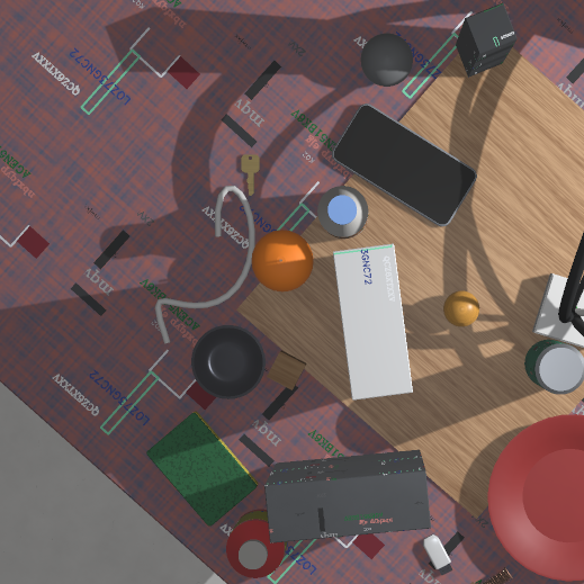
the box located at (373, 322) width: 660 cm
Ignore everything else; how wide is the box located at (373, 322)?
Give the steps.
660 cm can't be right, so I'll go by the picture.
Depth ≈ 173.1 cm
Edge pixels: (342, 325), (403, 318)
Span in pixels = sqrt((403 - 342)^2 + (325 - 318)^2) = 61 px
Focal length ≈ 1750 px
True span = depth * span in pixels / focal length = 173.1 * 61 / 1750 = 6.0 cm
